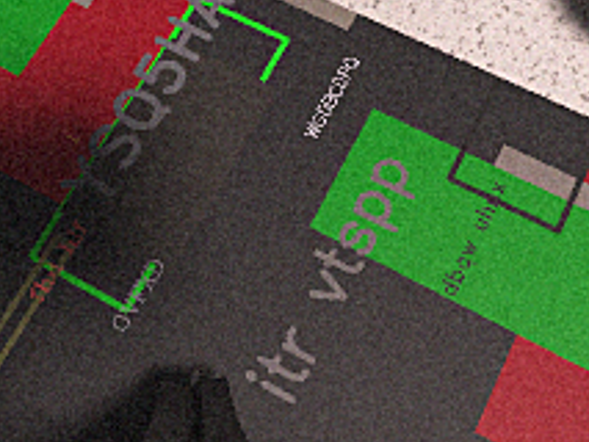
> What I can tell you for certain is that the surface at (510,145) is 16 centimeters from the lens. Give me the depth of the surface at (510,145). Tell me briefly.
According to the information above, 16 centimeters.
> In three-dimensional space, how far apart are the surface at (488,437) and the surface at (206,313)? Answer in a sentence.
I get 5.5 centimeters.
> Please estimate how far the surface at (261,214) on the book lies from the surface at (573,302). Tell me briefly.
6 centimeters
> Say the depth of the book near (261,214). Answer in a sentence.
The depth is 15.3 centimeters.
